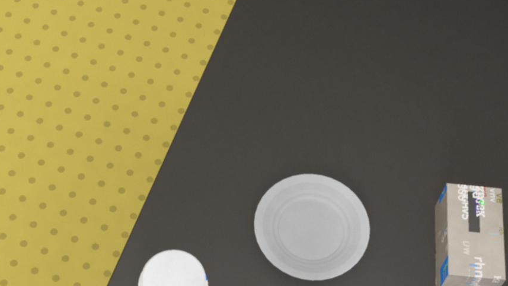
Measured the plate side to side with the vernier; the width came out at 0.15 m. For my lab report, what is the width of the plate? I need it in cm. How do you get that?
Actual span ≈ 15.0 cm, as given
Answer: 15.0 cm
